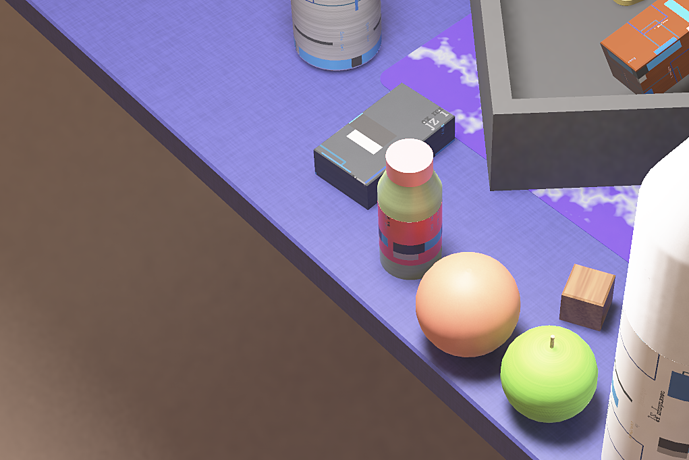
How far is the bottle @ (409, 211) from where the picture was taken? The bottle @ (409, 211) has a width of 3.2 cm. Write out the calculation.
Real span = 3.2 cm (given)
Edges: (378, 209), (442, 209)
Span in the image = 442 - 378 = 64 px
Focal length ≈ 1670 px
Depth = focal length × real span / span in the image = 1670 × 3.2 / 64 = 83.5 cm
